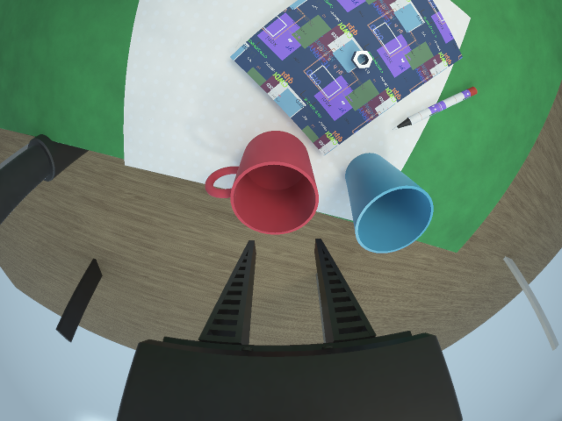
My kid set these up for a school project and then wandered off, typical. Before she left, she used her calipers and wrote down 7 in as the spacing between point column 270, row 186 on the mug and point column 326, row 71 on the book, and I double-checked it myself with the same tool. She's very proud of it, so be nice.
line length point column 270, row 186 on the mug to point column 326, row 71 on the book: 7 in.
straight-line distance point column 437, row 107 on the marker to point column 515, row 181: 70 in.
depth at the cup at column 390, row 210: 12 in.
